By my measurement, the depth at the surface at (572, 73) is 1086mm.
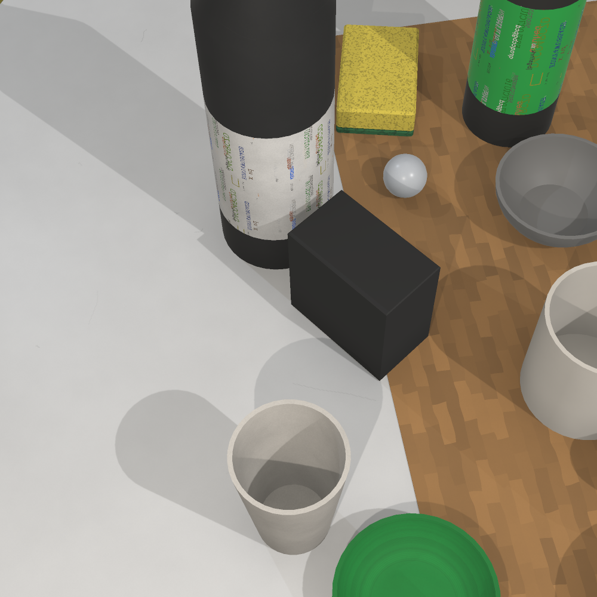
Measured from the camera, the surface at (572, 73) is 1086mm away.
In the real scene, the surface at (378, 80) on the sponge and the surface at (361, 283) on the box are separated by 306mm, point to point.
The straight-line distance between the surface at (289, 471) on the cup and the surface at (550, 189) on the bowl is 394mm.
